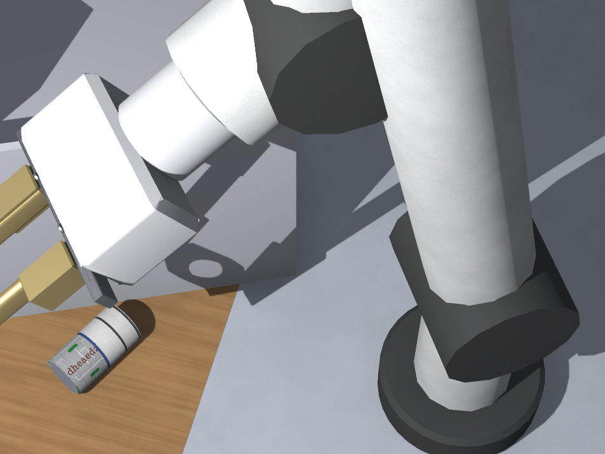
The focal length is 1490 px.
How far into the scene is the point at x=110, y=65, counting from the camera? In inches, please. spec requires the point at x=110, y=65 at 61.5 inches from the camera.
47.4
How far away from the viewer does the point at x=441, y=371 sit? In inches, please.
38.6
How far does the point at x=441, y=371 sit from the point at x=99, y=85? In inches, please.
14.2
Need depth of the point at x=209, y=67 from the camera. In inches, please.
26.4
